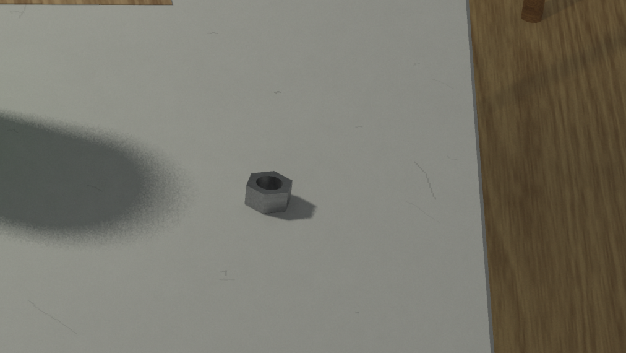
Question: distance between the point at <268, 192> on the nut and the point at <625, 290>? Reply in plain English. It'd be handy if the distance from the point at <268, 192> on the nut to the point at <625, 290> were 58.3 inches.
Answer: Somewhere around 70.9 inches.

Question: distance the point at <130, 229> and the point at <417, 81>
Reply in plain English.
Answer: Somewhere around 8.2 inches.

